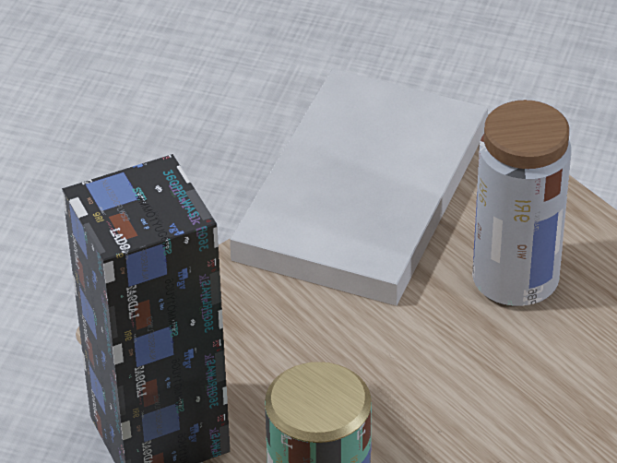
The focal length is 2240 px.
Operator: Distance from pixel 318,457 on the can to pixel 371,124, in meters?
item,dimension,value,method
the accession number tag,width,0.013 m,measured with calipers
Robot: That's roughly 0.41 m.
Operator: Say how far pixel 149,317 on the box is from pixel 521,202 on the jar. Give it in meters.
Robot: Estimated: 0.29 m.
